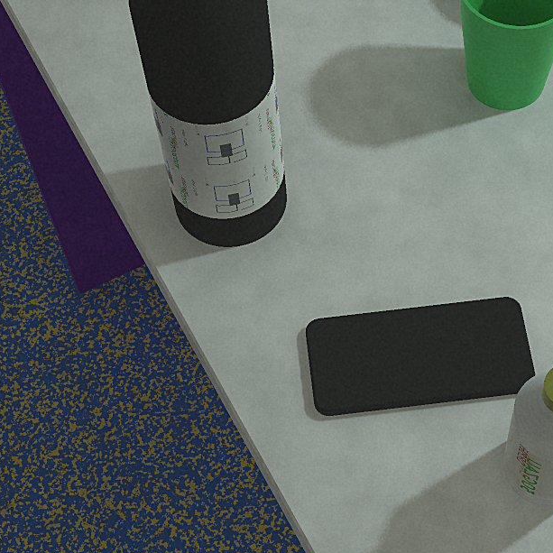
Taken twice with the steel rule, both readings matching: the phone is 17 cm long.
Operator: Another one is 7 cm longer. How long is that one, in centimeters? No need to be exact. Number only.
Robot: 24
